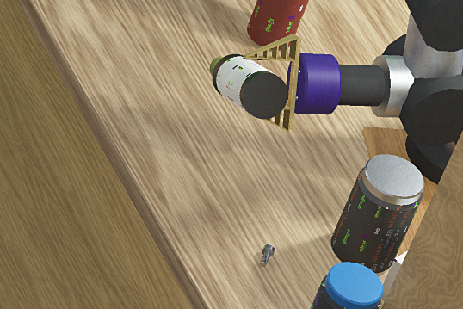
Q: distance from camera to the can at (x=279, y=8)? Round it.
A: ~361 cm.
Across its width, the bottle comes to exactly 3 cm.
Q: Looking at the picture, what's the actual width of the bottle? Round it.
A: 3 cm.
